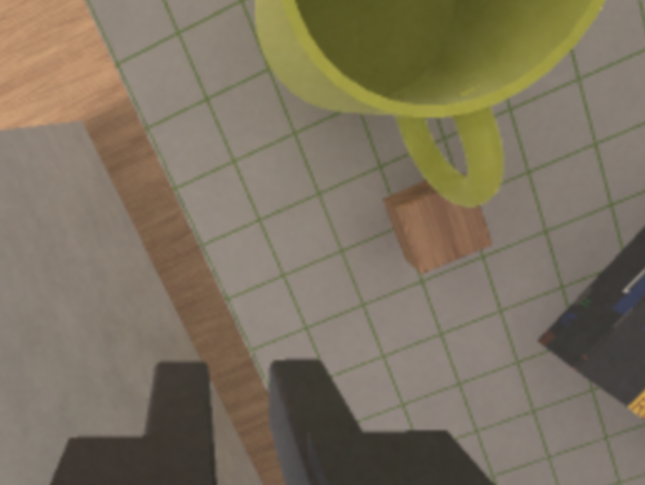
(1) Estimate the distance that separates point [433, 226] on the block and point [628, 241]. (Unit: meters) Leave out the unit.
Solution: 0.1
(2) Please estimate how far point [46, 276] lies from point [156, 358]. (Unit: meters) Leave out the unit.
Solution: 0.332
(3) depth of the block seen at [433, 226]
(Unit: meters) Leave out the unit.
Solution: 0.261
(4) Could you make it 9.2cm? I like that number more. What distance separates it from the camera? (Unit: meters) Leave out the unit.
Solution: 0.261
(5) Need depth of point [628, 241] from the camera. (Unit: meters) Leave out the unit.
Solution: 0.304
